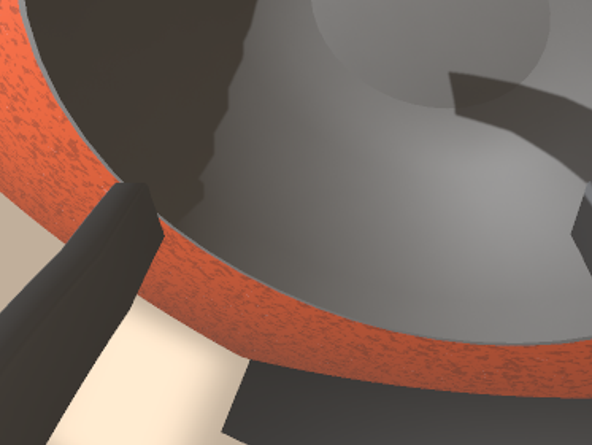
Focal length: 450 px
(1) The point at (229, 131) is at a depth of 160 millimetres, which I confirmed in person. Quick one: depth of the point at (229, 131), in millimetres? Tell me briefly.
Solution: 160 millimetres, going by the figure you gave.
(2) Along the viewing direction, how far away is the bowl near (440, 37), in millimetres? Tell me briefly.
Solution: 123 millimetres from the camera.
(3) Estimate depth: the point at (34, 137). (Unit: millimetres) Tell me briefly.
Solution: The camera is 348 millimetres from the point at (34, 137).
